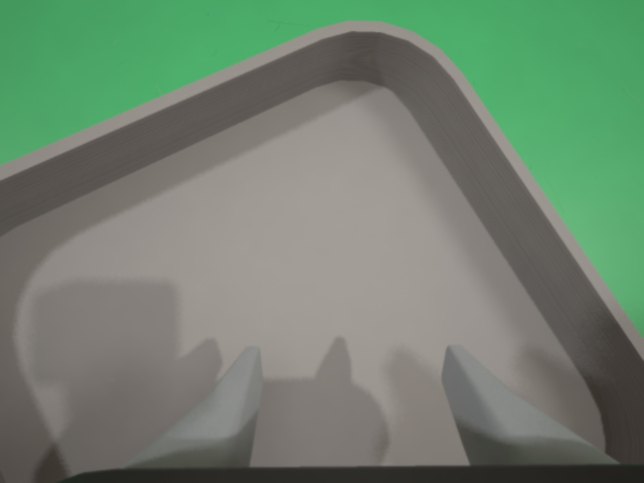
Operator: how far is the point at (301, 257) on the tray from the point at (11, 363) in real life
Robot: Around 6.1 inches.
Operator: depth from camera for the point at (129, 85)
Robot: Around 8.6 inches.
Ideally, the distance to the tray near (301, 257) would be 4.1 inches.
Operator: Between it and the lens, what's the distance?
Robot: Around 8.1 inches.
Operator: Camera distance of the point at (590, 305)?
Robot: Around 7.2 inches.
